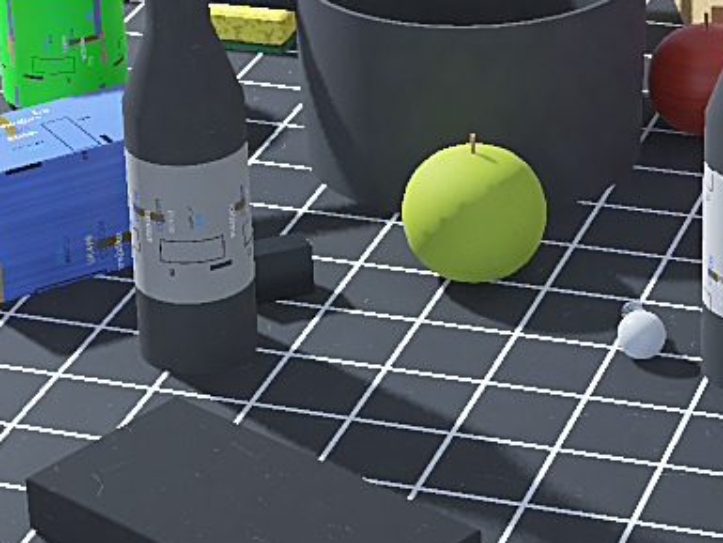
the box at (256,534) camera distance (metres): 1.33
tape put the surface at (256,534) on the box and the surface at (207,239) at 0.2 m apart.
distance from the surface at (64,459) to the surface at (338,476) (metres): 0.13
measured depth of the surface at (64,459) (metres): 1.38
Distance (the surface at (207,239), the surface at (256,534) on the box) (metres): 0.2
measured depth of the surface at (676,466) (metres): 1.4
